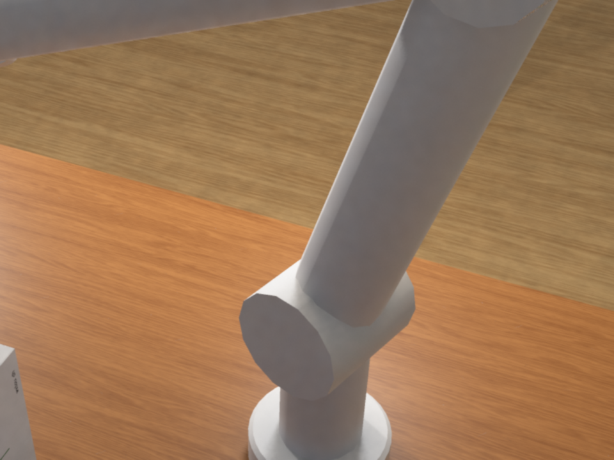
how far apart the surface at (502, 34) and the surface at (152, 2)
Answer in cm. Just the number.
21.8
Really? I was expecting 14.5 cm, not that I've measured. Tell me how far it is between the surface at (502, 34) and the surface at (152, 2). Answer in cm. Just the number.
21.8
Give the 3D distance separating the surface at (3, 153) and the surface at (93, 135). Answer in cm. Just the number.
161.3
